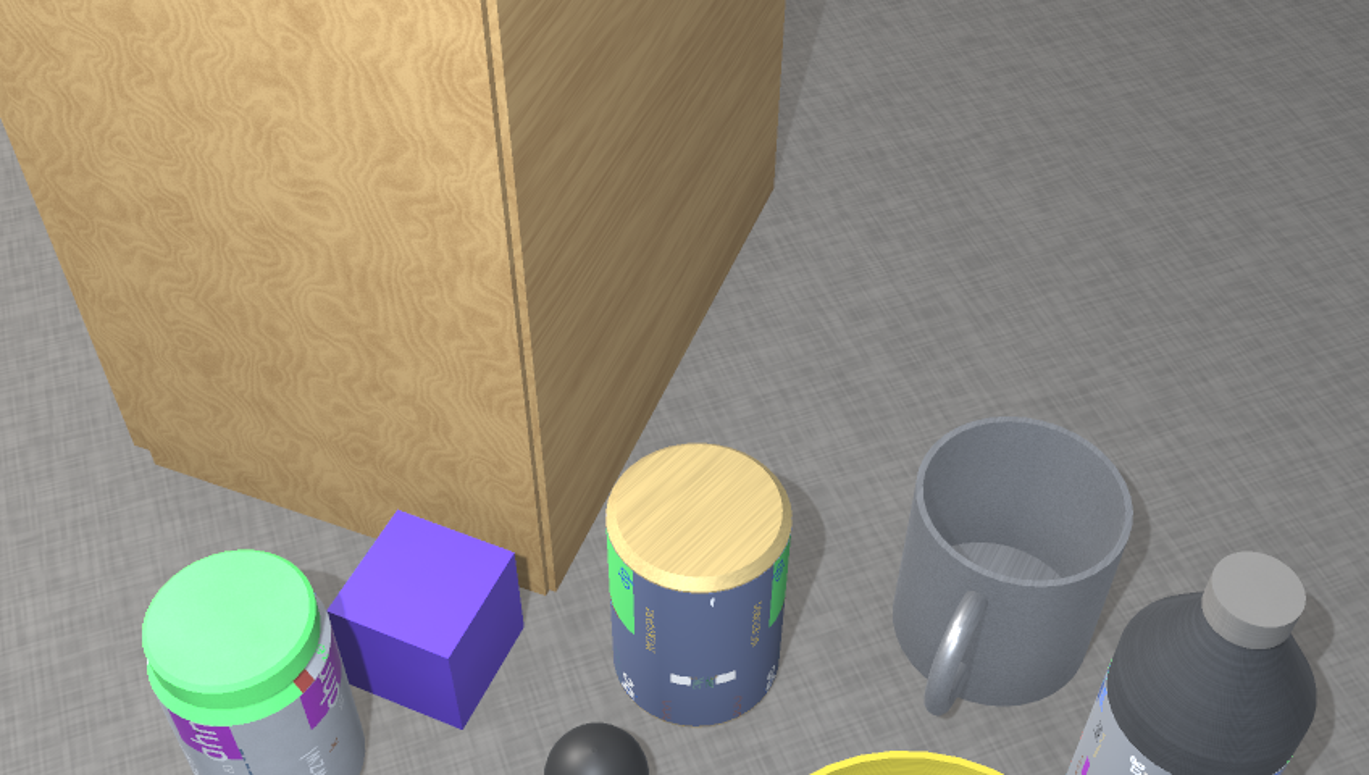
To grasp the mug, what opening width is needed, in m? About 0.085 m
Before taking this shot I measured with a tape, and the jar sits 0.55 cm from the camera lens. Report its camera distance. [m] I think there's been a mix-up: it looks like 0.551 m, not 0.55 cm.
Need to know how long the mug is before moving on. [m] About 0.126 m
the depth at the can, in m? About 0.583 m
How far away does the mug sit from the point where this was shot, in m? About 0.713 m
